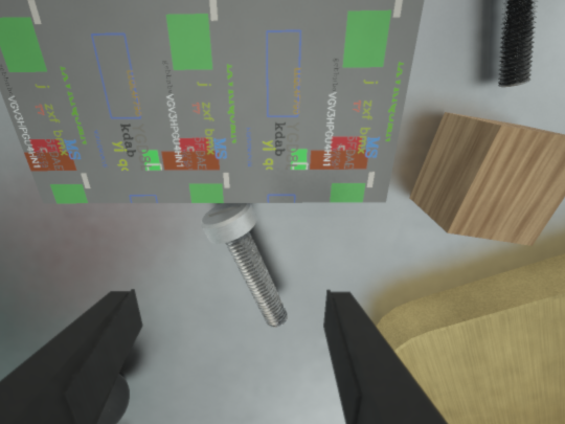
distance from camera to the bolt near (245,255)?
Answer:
16.3 cm.
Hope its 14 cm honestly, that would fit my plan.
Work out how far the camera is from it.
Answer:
16.3 cm.
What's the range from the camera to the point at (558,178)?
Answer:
12.8 cm.
